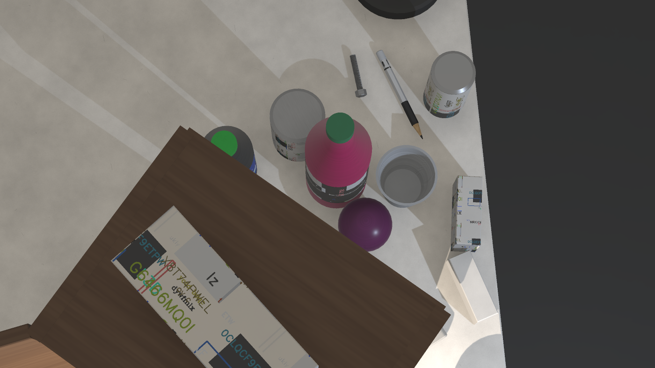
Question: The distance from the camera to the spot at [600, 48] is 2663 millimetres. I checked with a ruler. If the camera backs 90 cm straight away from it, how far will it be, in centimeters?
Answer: 356.3 cm.

